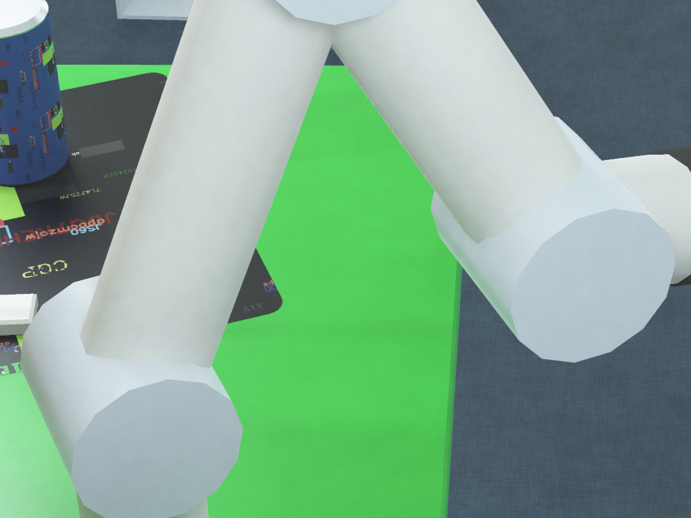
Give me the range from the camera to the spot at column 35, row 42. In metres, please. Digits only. 1.434
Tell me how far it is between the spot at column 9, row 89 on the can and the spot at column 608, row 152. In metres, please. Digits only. 1.724
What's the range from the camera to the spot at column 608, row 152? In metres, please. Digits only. 3.063
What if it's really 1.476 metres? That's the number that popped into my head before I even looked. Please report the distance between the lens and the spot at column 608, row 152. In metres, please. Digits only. 3.063
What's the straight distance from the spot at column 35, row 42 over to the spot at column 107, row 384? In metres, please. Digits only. 0.485
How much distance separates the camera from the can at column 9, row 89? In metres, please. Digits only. 1.442
